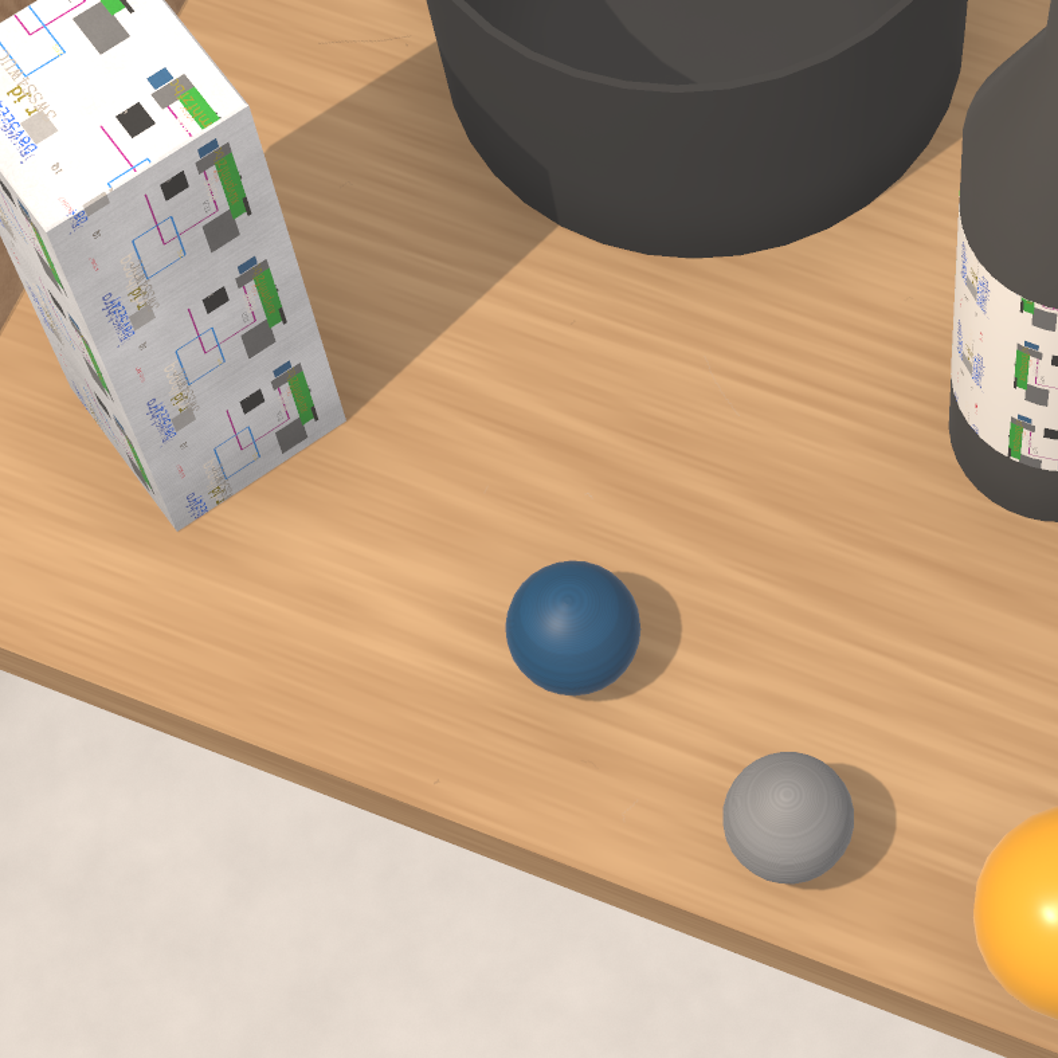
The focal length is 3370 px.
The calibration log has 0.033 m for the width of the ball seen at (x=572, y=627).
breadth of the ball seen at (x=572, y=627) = 0.033 m
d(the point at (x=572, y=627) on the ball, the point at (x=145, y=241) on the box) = 0.145 m
